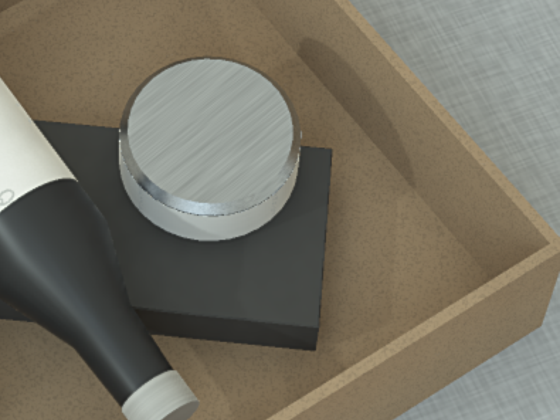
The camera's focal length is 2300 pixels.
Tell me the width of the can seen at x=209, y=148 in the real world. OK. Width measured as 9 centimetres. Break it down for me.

True size = 9.0 cm (given)
There's nothing to calculate: the width is 9.0 cm.
